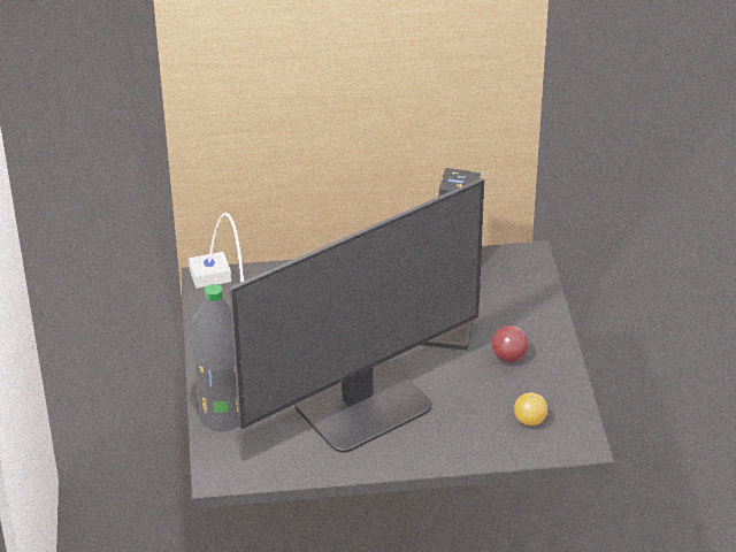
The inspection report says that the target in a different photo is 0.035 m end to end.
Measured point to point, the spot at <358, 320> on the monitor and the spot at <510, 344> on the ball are 0.4 m apart.
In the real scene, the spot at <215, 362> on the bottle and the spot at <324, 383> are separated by 0.2 m, point to point.
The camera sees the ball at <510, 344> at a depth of 3.5 m.
